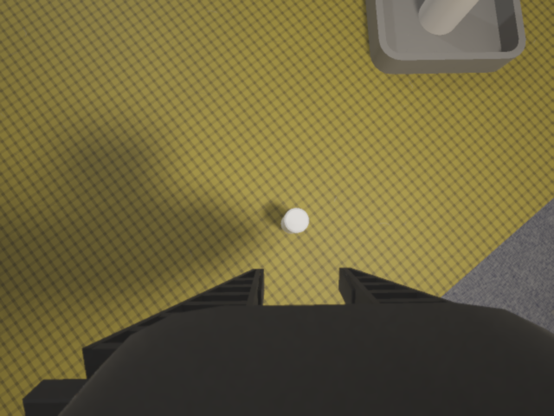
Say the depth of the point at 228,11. 301 millimeters
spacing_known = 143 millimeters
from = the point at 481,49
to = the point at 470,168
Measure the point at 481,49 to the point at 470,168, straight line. 143 millimeters
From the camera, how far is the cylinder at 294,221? 226 millimeters
